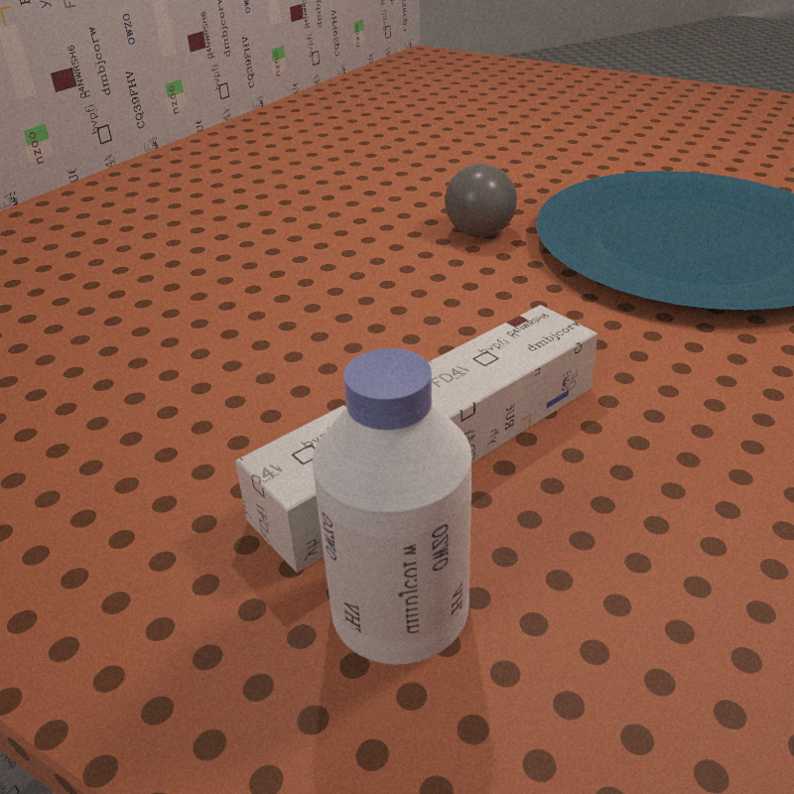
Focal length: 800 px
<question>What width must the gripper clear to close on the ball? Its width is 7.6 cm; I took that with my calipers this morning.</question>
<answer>7.6 cm.</answer>
